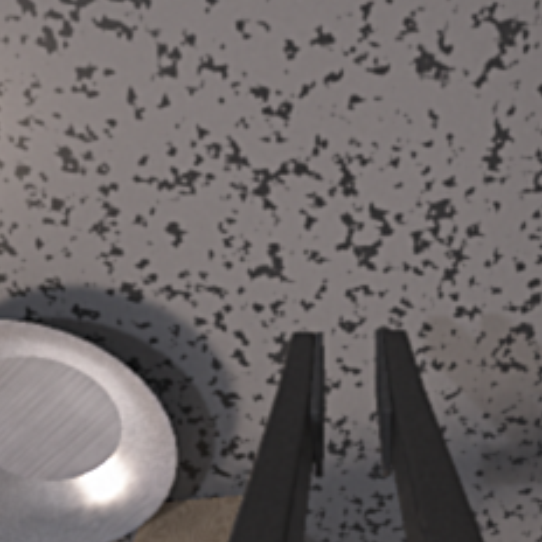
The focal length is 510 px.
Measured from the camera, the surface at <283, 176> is 22.5 cm away.
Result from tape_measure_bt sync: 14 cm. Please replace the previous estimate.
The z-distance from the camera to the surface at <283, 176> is 14 cm.
